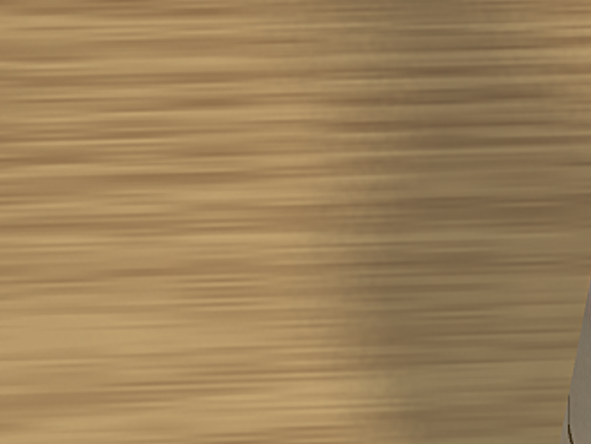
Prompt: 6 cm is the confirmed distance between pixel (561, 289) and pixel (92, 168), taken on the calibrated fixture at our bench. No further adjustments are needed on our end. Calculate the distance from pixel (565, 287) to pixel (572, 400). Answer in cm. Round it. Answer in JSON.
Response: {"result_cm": 9}

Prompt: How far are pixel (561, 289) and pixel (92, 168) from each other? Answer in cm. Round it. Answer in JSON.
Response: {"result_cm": 6}

